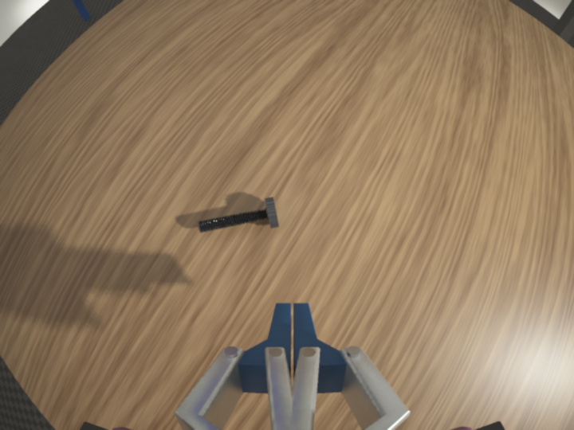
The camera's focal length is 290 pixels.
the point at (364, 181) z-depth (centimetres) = 19.8
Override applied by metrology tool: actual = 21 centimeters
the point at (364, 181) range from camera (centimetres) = 21
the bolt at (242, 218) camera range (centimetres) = 18.8
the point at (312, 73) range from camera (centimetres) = 24.6
